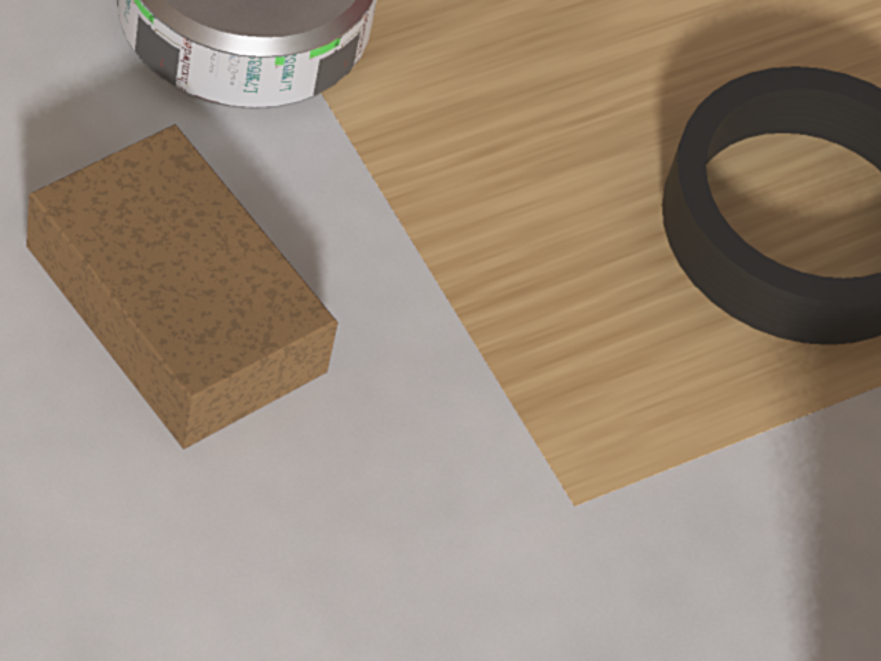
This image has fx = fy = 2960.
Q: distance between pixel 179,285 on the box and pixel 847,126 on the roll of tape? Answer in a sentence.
Measured in 3D, the distance from pixel 179,285 on the box to pixel 847,126 on the roll of tape is 242 mm.
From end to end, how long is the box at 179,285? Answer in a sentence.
Along its longest axis, the box at 179,285 measures 92 mm.
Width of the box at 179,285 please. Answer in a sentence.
The true width of the box at 179,285 is 59 mm.
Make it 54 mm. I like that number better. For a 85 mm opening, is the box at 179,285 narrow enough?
yes
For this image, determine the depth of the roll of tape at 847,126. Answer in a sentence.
In camera coordinates, the roll of tape at 847,126 has a depth of 986 mm.
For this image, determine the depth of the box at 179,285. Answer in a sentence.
The camera is separated from the box at 179,285 by 890 mm.
